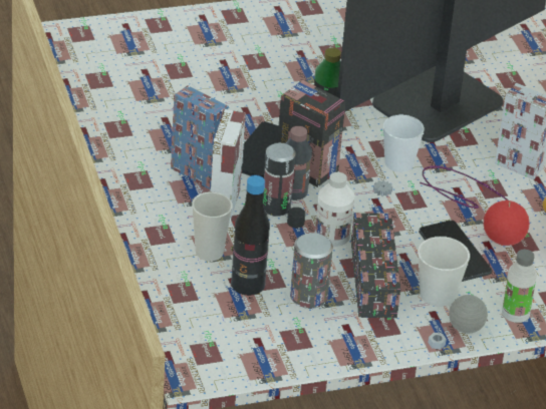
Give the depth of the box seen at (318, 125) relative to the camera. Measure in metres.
about 4.24 meters
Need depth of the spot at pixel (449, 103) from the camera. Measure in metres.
about 4.52 meters
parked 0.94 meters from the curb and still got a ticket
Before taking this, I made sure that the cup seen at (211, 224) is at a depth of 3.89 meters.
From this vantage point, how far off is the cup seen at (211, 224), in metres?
3.89 meters
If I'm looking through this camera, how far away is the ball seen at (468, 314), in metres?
about 3.81 meters
